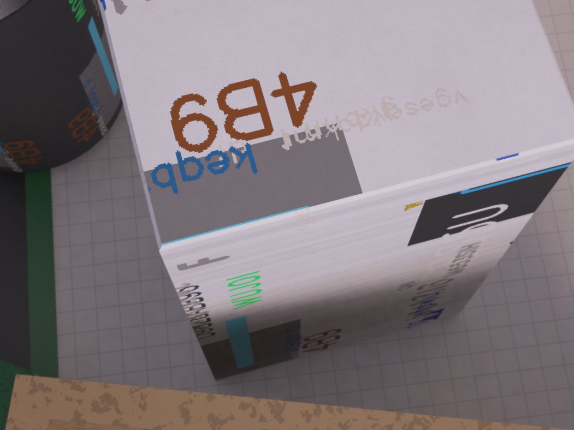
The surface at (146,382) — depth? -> 347 mm.
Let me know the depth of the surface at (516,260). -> 361 mm.
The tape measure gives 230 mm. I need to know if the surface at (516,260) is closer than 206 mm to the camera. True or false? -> False.
